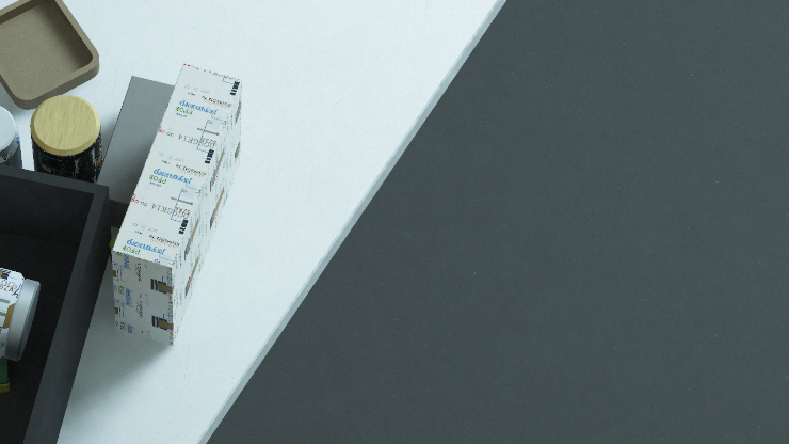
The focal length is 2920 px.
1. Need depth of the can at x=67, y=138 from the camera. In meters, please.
2.73 m.
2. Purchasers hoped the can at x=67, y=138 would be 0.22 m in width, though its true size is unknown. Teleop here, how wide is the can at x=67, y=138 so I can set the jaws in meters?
0.06 m.
